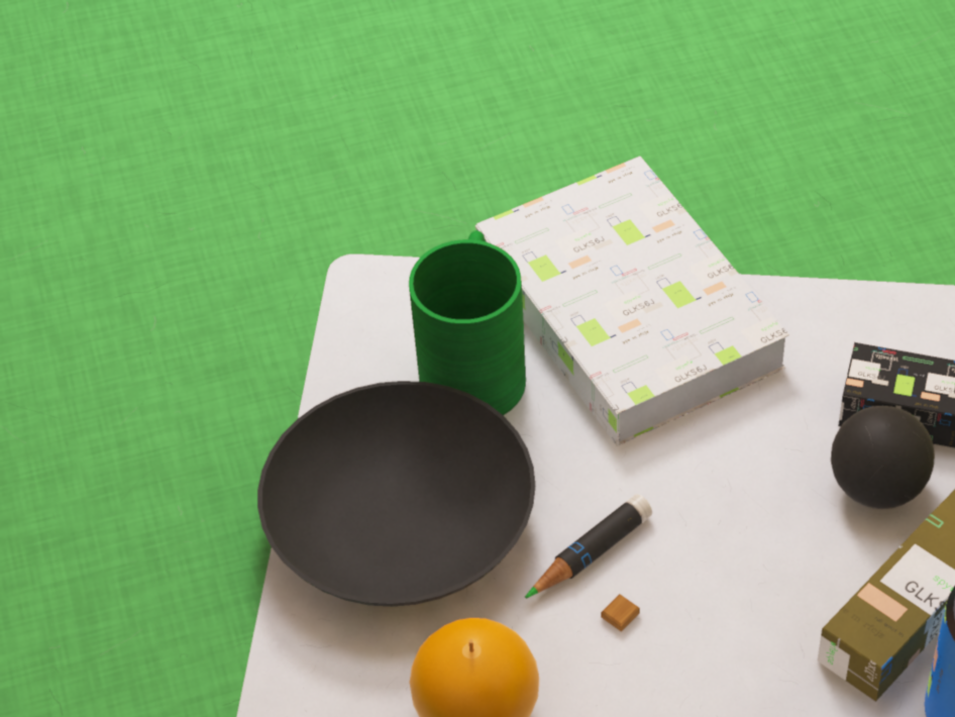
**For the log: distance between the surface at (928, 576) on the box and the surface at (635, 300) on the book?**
Approx. 1 ft.

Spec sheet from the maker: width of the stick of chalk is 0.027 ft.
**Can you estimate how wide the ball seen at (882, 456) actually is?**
Approx. 0.2 ft.

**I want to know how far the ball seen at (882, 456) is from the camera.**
Approx. 4.4 ft.

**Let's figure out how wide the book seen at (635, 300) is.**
Approx. 0.5 ft.

